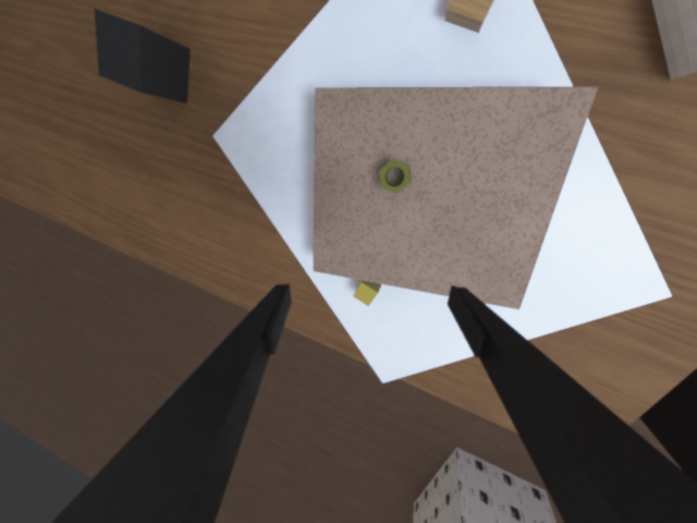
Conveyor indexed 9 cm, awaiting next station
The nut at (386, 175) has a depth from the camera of 23 cm.
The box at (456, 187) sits 23 cm from the camera.
